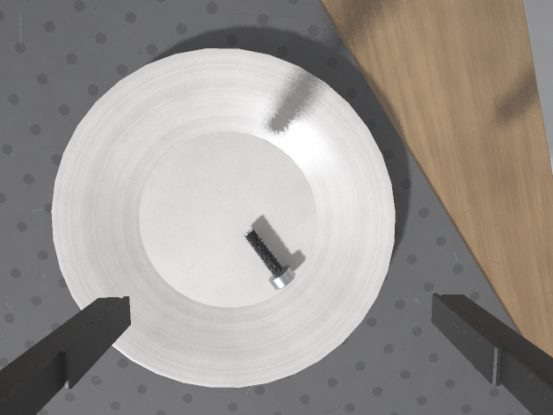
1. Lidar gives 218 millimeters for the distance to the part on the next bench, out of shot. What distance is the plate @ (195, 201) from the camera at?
217 millimeters
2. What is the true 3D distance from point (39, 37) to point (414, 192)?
240 millimeters
